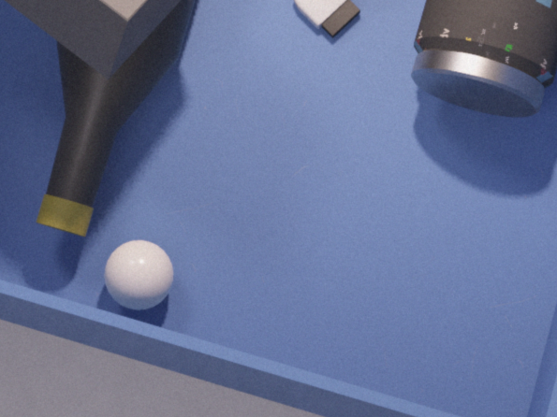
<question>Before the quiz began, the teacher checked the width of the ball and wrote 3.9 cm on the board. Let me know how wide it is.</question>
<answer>3.9 cm</answer>
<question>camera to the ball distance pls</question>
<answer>approximately 119.1 cm</answer>
